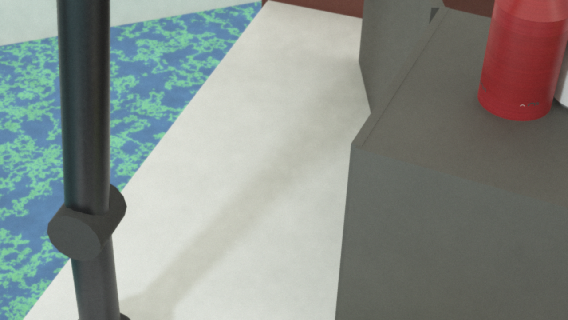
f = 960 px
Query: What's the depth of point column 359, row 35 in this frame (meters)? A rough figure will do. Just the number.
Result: 1.52
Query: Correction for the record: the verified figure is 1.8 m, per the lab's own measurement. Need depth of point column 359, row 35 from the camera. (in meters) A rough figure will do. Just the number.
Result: 1.8
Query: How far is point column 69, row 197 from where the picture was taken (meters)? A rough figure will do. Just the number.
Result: 0.99
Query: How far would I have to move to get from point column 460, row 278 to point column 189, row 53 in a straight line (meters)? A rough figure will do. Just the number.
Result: 2.68
